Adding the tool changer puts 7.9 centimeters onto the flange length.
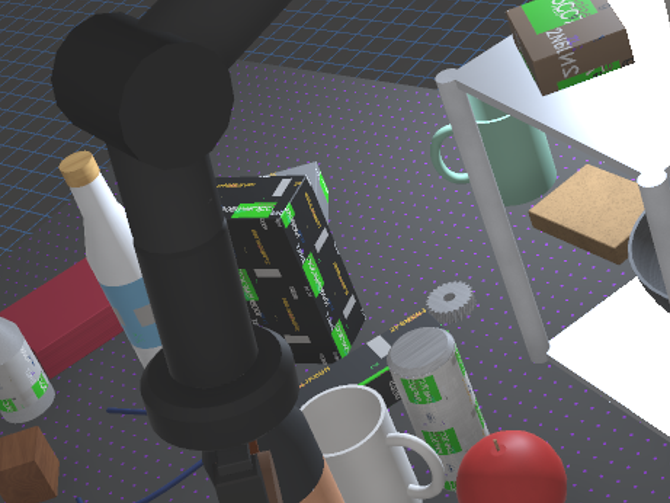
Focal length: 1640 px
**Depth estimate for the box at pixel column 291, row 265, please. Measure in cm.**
140.1 centimeters.

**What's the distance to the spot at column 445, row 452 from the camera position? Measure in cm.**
126.2 centimeters.

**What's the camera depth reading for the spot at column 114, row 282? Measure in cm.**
146.3 centimeters.

